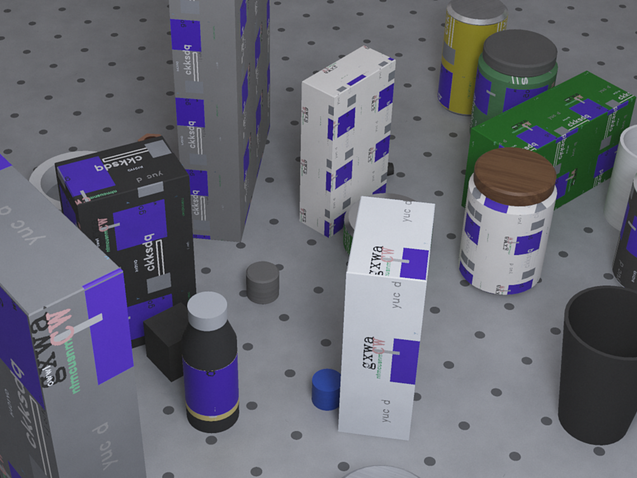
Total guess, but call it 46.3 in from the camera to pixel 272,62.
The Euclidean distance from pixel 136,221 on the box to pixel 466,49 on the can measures 18.9 in.
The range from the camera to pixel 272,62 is 53.9 in.
